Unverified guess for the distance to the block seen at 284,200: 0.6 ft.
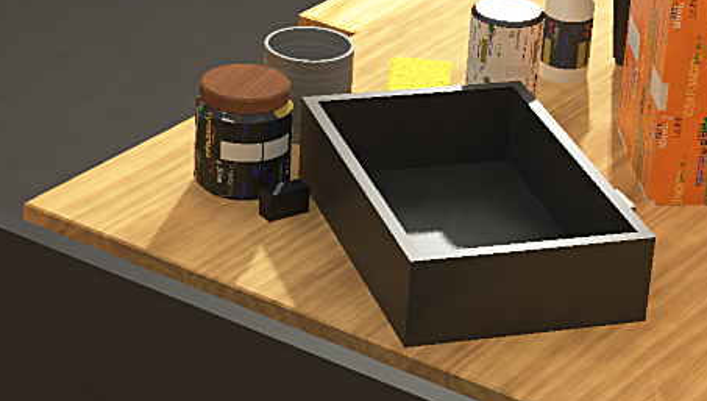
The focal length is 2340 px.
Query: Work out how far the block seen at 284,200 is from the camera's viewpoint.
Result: 6.4 ft
